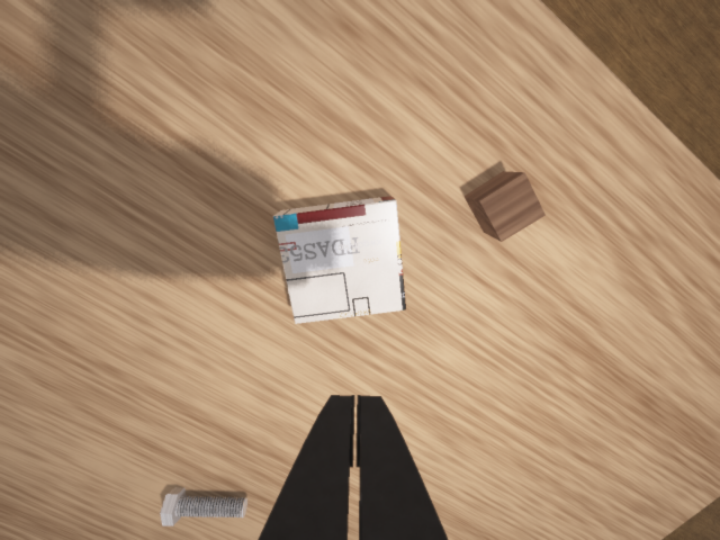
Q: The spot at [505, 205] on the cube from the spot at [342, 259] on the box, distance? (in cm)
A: 10.9
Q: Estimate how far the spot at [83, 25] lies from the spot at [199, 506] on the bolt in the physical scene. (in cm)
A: 37.5
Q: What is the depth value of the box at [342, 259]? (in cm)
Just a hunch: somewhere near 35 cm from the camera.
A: 22.3
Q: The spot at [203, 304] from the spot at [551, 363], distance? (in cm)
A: 29
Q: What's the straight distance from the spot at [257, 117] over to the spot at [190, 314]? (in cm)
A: 15.5
